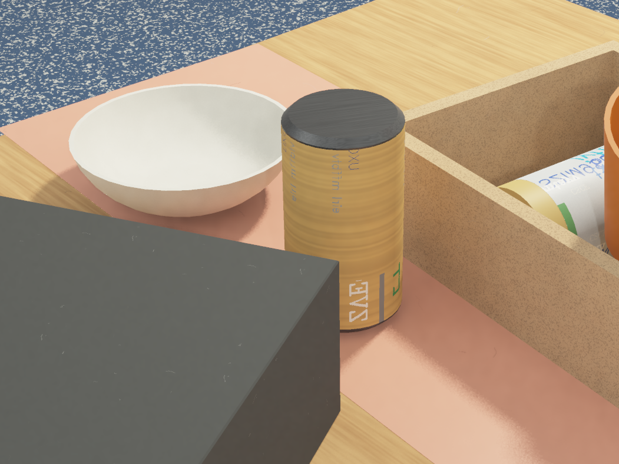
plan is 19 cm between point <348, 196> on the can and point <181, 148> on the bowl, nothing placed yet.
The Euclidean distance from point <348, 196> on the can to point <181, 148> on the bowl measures 25 cm.
